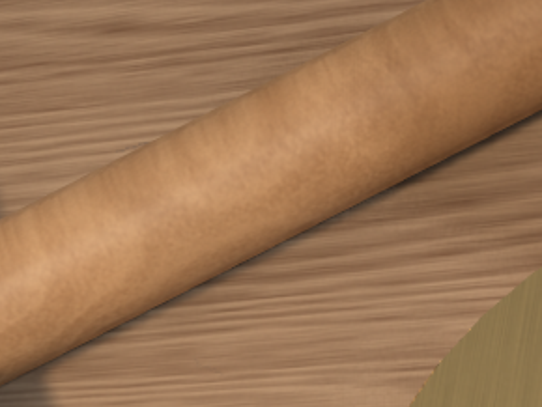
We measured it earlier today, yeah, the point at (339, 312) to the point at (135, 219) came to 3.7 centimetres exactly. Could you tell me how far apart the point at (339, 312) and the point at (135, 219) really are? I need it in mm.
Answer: 37
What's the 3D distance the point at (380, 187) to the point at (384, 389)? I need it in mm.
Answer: 41
